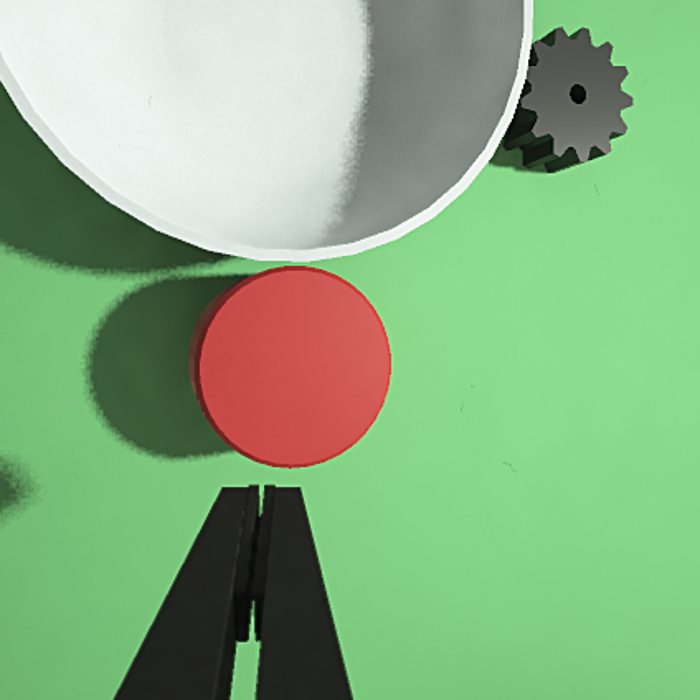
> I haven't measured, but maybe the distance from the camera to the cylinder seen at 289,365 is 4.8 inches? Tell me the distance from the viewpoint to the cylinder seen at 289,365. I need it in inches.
Approx. 6.3 inches.
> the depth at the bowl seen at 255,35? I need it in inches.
Approx. 7 inches.
